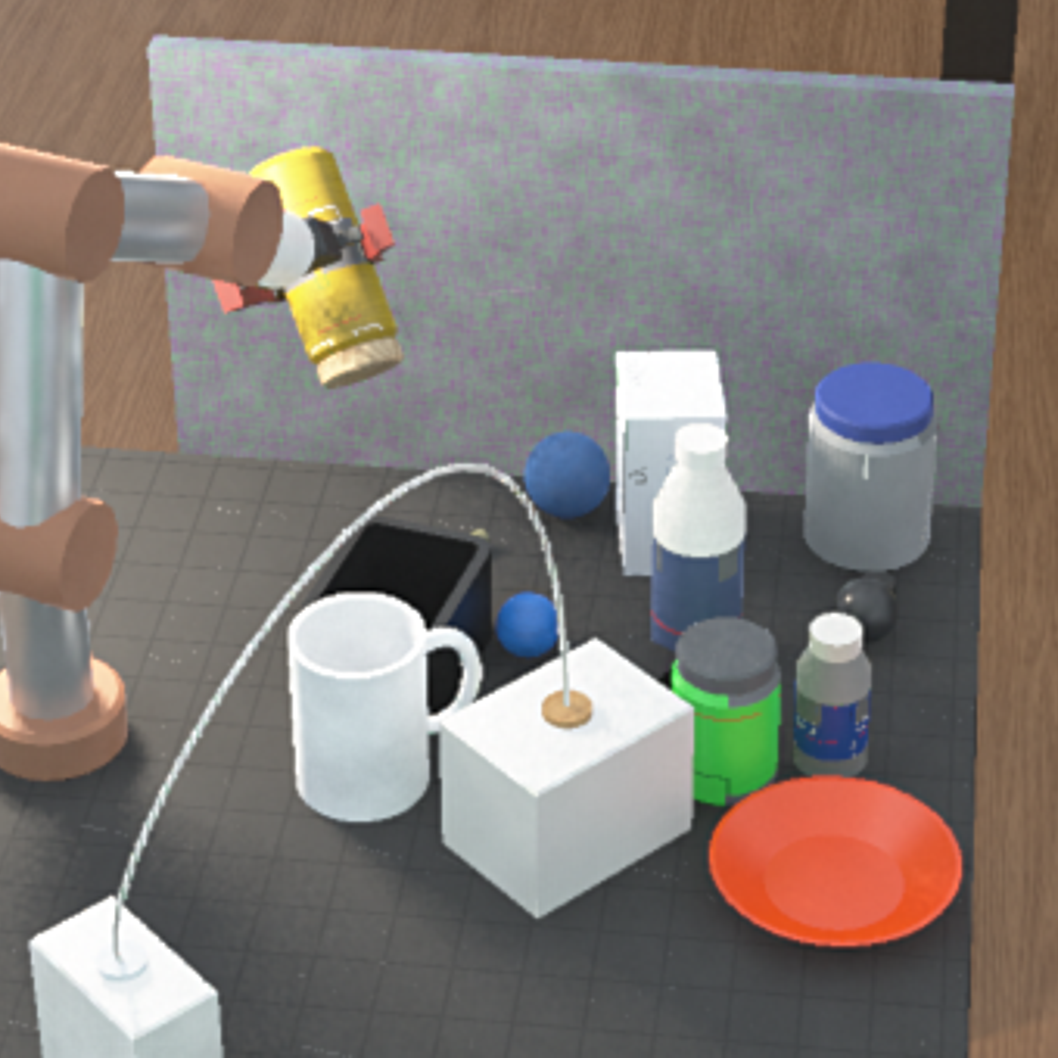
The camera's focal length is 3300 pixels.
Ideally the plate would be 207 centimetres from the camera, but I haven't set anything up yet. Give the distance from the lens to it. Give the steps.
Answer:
Physical size ~ 14.1 cm
Endpoints: (711, 860), (959, 860)
Size in pixels = 959 - 711 = 248 px
Distance from the camera = focal length * physical size / size in pixels = 3300 * 14.1 / 248 = 187.6 cm
